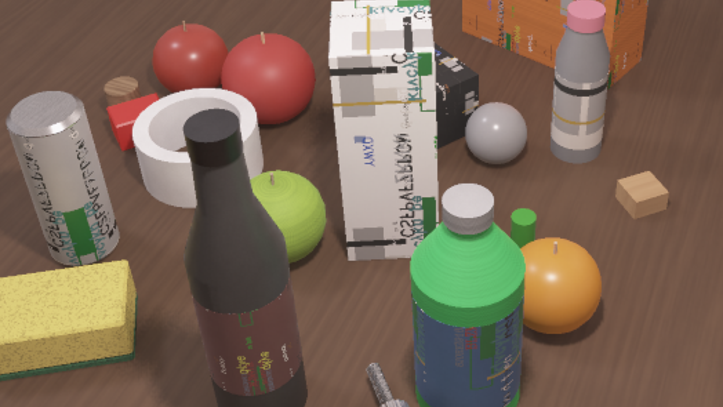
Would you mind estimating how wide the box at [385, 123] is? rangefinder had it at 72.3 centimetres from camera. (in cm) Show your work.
Distance from the camera ≈ 72.3 cm (your figure)
Edges: (336, 131), (435, 127)
Size in the image = sqrt((435 - 336)^2 + (131 - 127)^2) = 99 px
Focal length ≈ 1040 px
Actual size = distance from the camera * size in the image / focal length = 72.3 * 99 / 1040 = 6.9 cm
